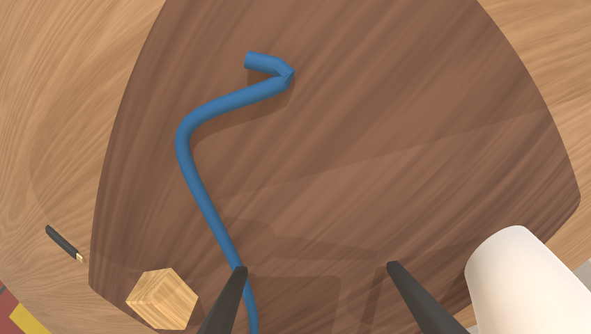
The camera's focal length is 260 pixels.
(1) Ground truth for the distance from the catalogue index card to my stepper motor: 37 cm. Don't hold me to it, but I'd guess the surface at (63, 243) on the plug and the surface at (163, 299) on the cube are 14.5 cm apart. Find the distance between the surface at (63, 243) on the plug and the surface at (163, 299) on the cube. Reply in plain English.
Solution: Around 12.1 cm, point to point.
